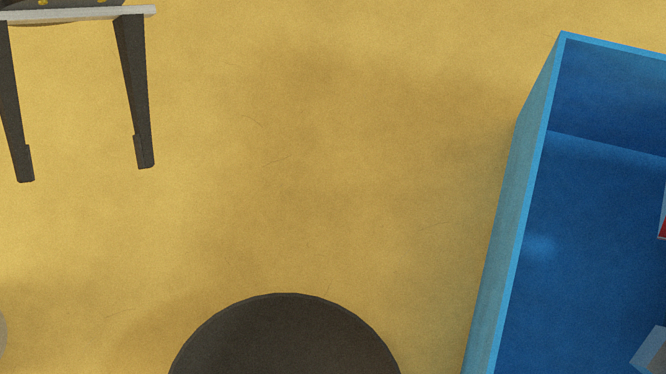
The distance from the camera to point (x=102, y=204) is 111.6 centimeters.
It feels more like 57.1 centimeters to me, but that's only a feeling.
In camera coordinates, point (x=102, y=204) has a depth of 111.6 centimeters.
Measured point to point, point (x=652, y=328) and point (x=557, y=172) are 14.7 centimeters apart.
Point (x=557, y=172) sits 112.1 centimeters from the camera.
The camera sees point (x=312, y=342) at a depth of 107.7 centimeters.
